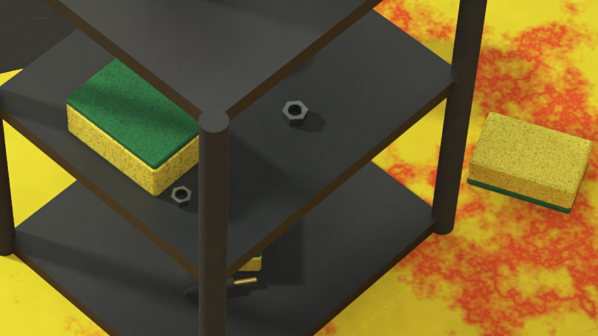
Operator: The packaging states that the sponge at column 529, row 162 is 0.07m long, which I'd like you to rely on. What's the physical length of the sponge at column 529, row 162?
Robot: 0.07m.
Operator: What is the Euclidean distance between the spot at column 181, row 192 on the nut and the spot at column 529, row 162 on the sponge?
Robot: 0.28m.
